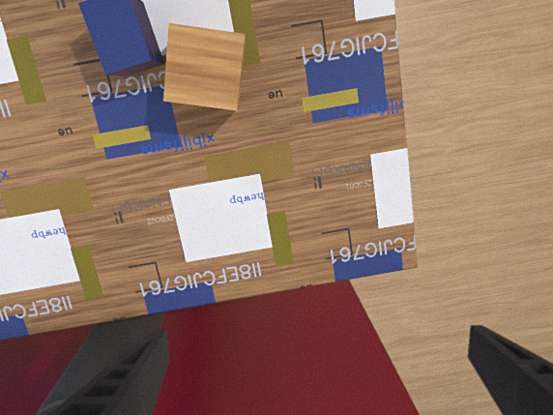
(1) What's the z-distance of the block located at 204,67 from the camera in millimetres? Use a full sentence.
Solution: The range from the camera to the block located at 204,67 is 334 mm.
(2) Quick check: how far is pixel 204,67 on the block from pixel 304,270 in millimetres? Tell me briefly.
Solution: Straight-line distance, pixel 204,67 on the block to pixel 304,270: 220 mm.
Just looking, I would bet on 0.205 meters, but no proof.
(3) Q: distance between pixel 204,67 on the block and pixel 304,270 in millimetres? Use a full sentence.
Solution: Going straight from pixel 204,67 on the block to pixel 304,270 covers 220 mm.
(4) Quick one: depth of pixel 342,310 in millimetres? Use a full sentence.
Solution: The z-distance from the camera to pixel 342,310 is 882 mm.
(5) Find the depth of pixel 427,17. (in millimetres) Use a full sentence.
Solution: Measured from the camera, pixel 427,17 is 1196 mm away.
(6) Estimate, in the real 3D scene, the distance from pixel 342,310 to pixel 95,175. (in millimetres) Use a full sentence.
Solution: The vector from pixel 342,310 to pixel 95,175 has a length of 611 mm.
